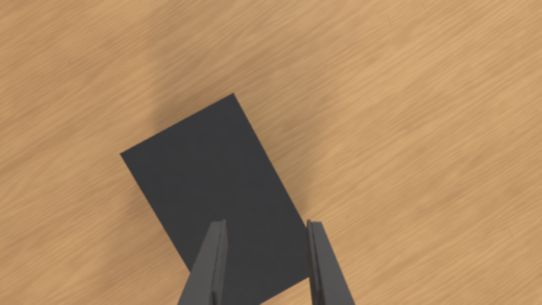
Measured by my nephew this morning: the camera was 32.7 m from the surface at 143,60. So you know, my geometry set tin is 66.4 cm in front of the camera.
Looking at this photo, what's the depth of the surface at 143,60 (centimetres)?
Roughly 32.7 cm. The 32.7 m figure must have the wrong number or unit.

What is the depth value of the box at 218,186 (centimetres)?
24.3 cm

